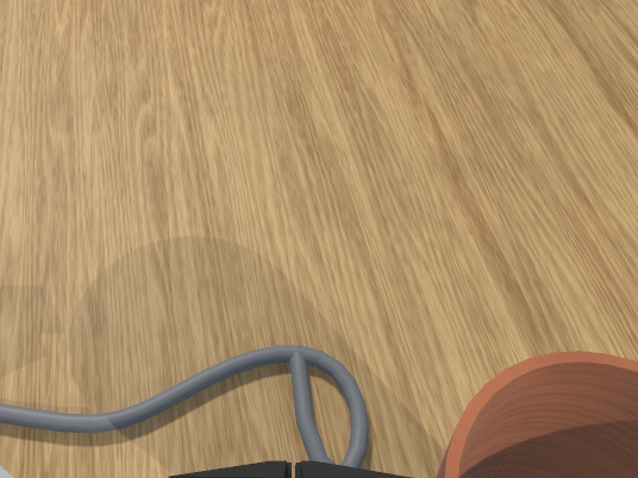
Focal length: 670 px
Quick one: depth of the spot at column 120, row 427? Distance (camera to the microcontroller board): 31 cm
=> 24.5 cm
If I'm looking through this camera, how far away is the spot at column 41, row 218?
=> 30.2 cm
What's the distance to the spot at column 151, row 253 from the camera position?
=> 29.8 cm
